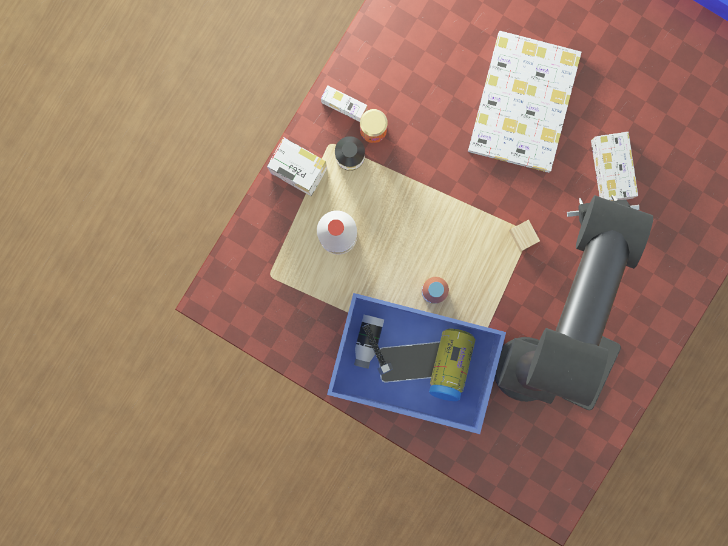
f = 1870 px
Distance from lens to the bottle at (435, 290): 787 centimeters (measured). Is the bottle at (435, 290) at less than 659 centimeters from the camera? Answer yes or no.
no

